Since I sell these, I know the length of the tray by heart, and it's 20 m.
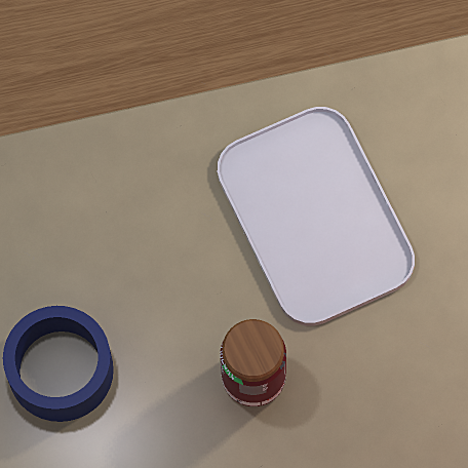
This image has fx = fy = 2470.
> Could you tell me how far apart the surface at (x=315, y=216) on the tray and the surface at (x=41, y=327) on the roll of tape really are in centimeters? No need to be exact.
28 cm
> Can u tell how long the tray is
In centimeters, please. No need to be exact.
Roughly 20 cm. The 20 m figure must have the wrong number or unit.
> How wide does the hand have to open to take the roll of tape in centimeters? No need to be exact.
10 cm
